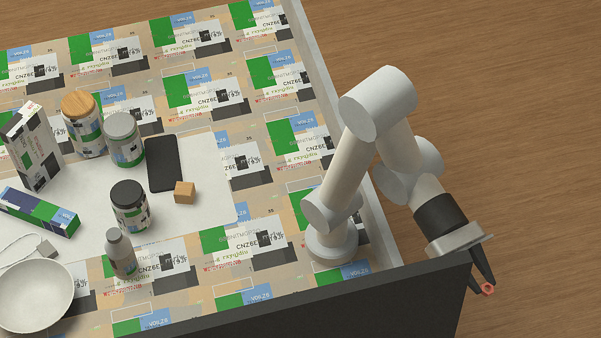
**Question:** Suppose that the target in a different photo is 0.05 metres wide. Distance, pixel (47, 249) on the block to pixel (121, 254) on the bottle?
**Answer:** roughly 0.2 metres

